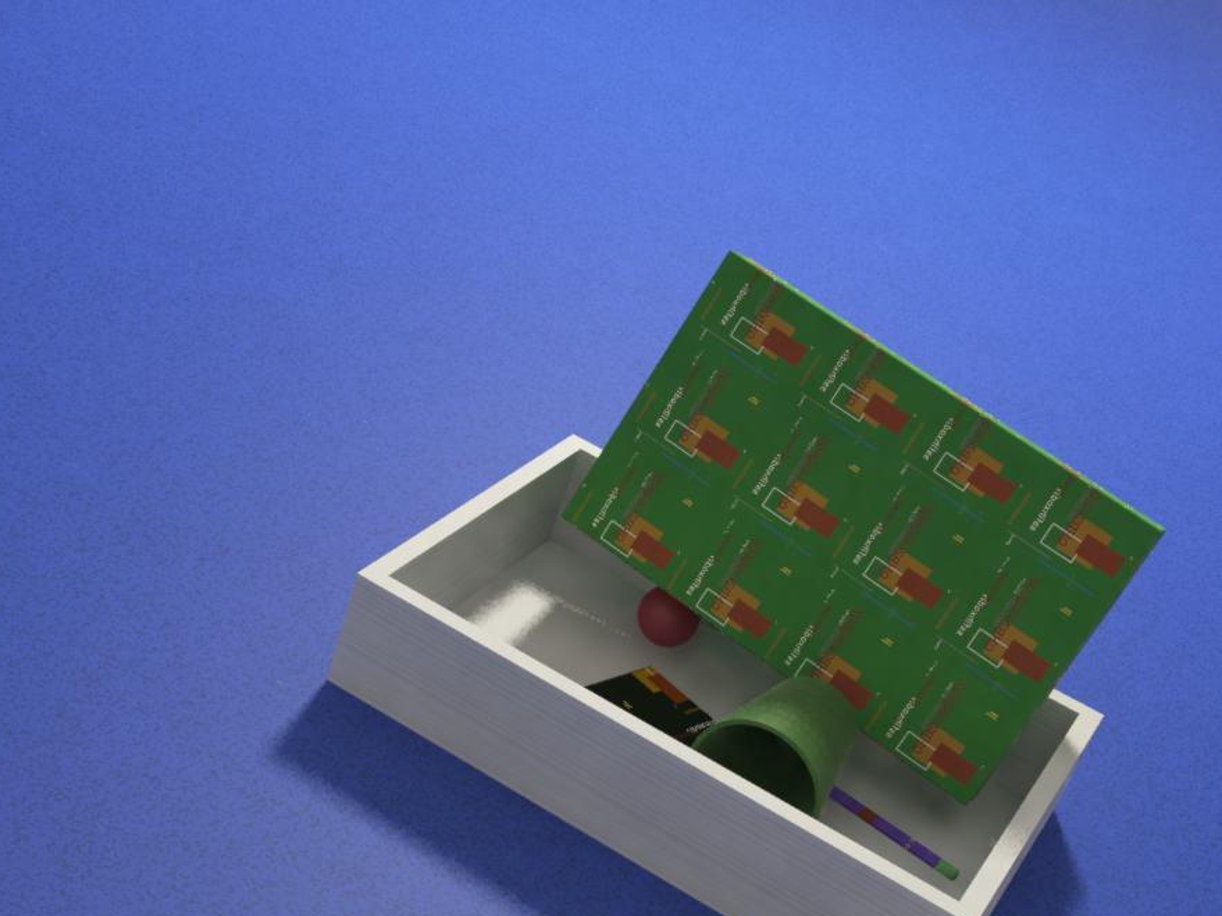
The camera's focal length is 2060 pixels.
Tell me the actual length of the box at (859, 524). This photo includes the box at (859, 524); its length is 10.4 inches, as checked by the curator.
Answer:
10.4 inches
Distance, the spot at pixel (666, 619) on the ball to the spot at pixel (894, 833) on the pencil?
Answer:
6.7 inches
